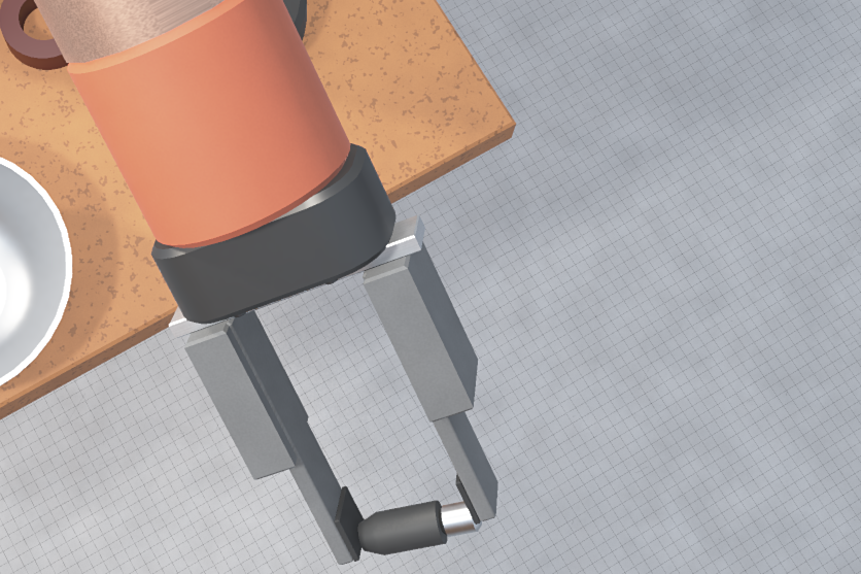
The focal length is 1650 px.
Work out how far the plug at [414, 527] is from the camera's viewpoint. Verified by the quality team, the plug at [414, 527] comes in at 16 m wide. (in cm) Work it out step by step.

16 m can't be right, so I'll go by the picture.
Actual span ≈ 1.6 cm
Endpoints: (415, 504), (423, 547)
Span in the image = √((423 − 415)² + (547 − 504)²) = 44 px
Distance = focal length × actual span / span in the image = 1650 × 1.6 / 44 = 60.0 cm
